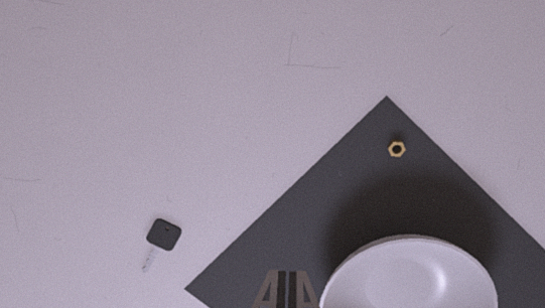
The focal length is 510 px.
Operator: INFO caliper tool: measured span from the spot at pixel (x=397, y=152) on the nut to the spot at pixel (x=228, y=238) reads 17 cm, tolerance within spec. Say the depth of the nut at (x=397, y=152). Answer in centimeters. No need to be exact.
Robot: 43 cm.
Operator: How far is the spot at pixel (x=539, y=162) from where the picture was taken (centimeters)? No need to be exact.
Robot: 43 cm.
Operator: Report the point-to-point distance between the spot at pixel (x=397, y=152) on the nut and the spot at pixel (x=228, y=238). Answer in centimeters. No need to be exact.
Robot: 17 cm.
